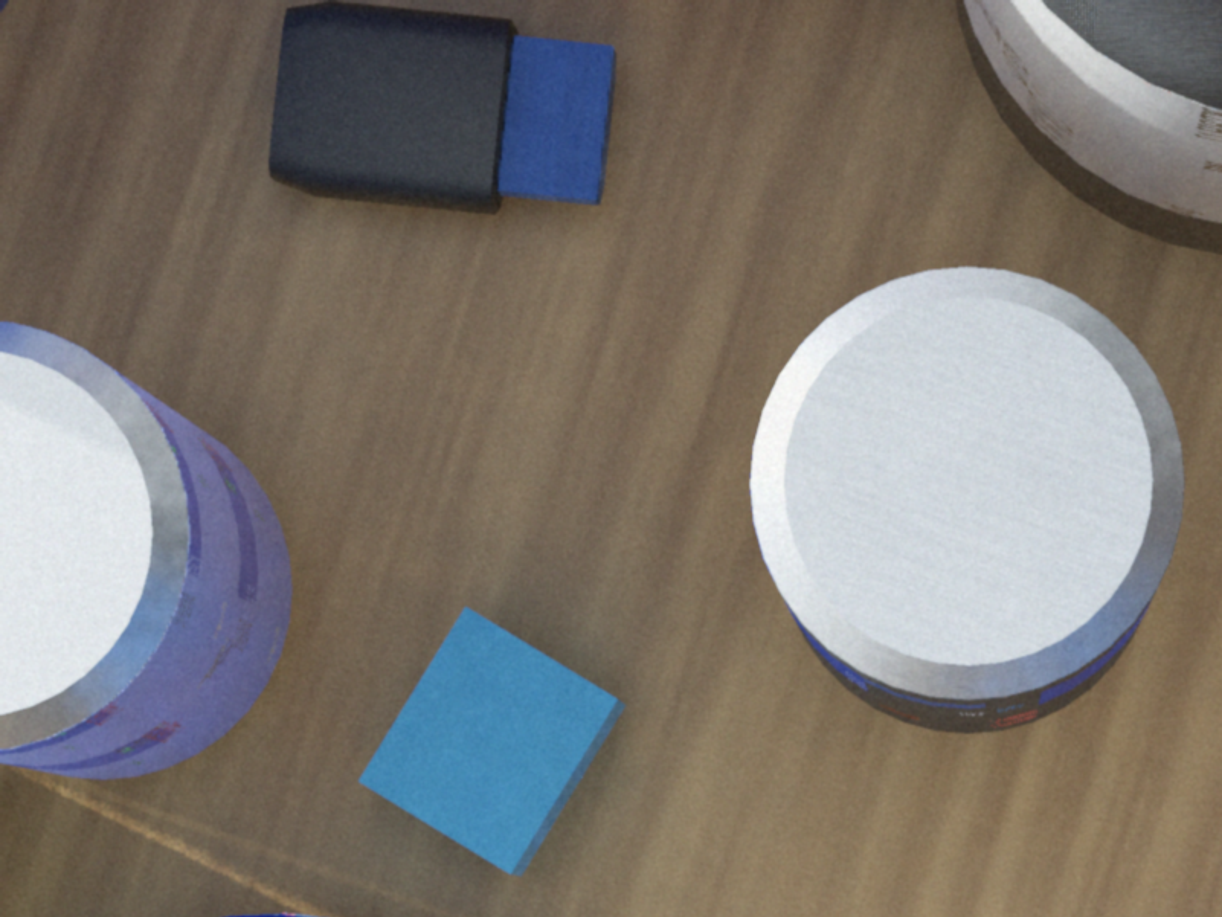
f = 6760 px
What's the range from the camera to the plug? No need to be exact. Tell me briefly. Around 37 in.
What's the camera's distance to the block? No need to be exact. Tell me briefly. About 37 in.
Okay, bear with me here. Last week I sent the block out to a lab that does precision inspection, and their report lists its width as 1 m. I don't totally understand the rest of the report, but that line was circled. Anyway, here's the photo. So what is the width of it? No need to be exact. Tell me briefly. 1 m can't be right. It looks like about 1 in.
